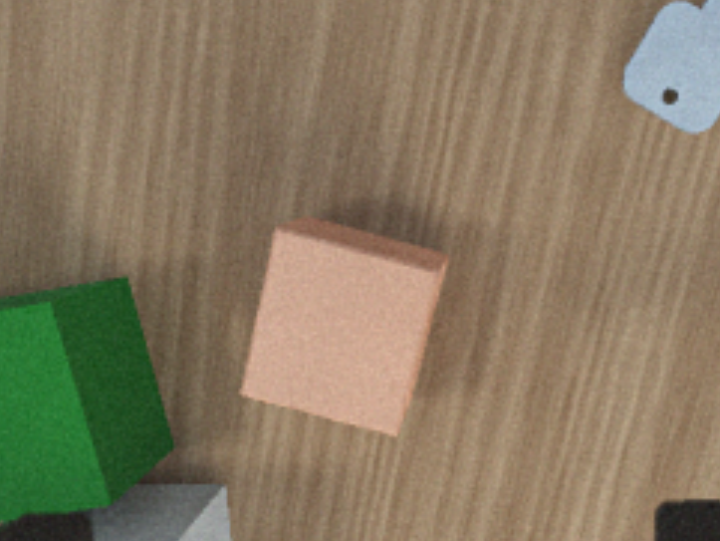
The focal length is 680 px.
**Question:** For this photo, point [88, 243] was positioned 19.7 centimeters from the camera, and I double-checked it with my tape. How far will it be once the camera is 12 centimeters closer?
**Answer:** 7.7 centimeters

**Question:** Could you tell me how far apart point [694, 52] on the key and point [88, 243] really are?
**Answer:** 16.2 centimeters

